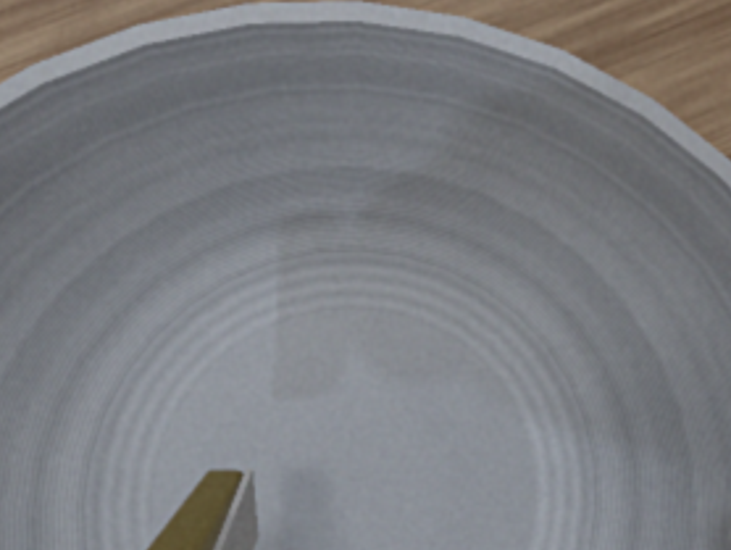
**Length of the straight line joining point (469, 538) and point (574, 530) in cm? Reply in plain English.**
Around 2.2 cm, point to point.

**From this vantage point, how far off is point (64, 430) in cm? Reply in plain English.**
19.9 cm, roughly.

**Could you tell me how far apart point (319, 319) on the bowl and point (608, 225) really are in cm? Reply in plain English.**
Estimated: 6.4 cm.

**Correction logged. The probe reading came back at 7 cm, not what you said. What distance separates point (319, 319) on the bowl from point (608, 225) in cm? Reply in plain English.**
According to the information above, 7 cm.

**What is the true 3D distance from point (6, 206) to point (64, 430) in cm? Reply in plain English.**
5.7 cm

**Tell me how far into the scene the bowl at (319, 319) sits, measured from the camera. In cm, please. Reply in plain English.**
That's 22 cm.

